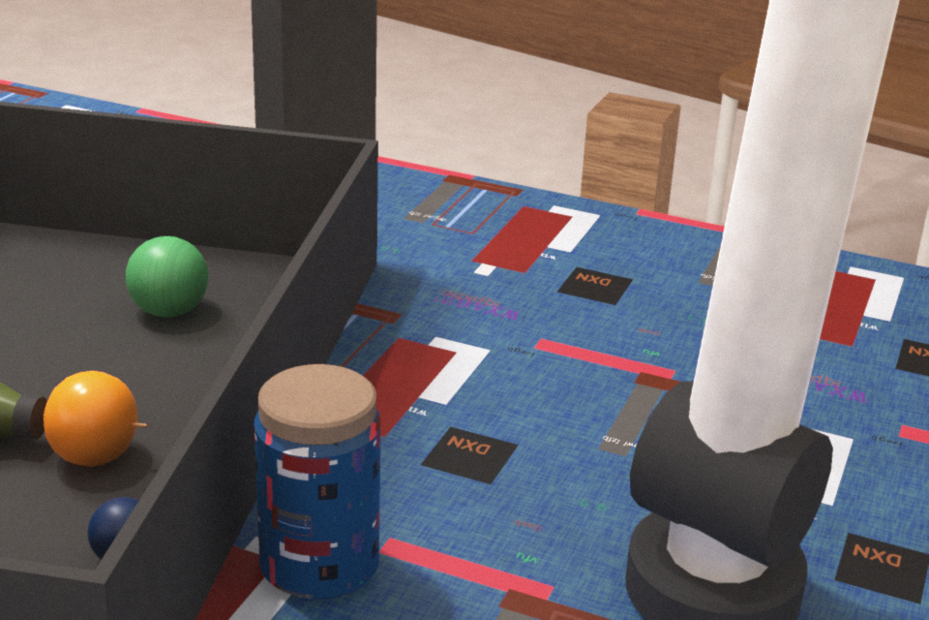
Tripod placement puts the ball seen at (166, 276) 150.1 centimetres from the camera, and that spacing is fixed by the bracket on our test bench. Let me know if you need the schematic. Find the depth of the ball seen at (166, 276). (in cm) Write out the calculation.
Depth ≈ 150.1 cm (given)
There's nothing to calculate: the depth is 150.1 cm.
